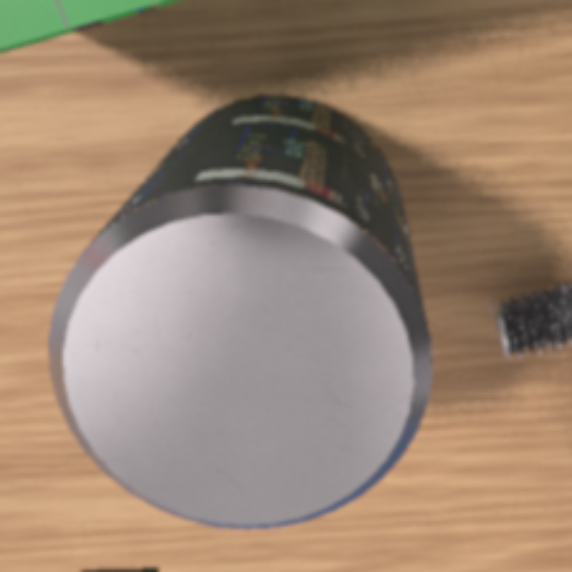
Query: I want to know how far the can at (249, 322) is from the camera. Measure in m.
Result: 0.166 m
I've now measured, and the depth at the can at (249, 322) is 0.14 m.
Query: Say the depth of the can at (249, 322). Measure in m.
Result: 0.14 m
